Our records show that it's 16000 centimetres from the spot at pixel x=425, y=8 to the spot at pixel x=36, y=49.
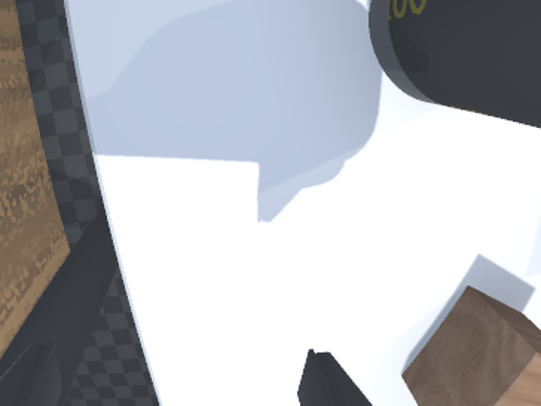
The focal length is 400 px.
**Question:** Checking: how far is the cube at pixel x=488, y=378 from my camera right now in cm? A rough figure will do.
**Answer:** 13 centimetres

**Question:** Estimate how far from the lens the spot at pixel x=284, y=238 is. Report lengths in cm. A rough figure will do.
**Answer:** 14 centimetres

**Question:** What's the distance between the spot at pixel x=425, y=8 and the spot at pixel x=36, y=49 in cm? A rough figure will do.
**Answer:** 16000 centimetres can't be right. It looks like about 92 centimetres.

